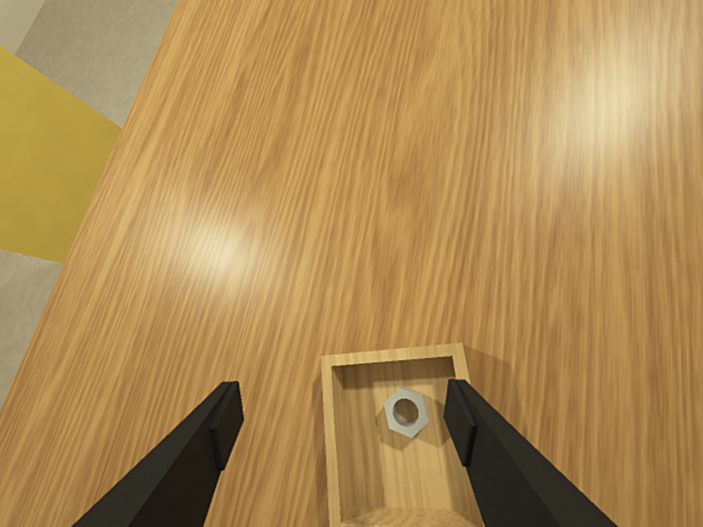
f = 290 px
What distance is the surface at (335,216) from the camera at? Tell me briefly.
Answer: About 263mm from the camera.
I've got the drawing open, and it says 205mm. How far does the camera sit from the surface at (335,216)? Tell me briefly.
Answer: 205mm.
